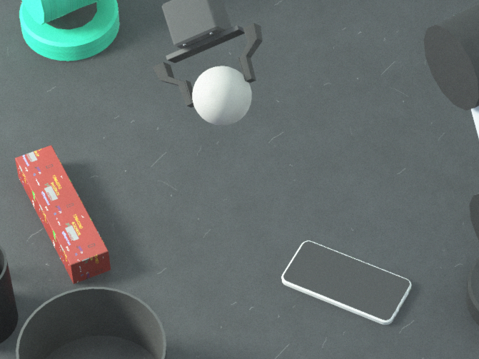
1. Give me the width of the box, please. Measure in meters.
Just about 0.05m.
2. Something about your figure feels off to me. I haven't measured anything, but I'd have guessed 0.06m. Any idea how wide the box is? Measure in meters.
The box: about 0.05m.
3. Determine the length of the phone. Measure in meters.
around 0.15m
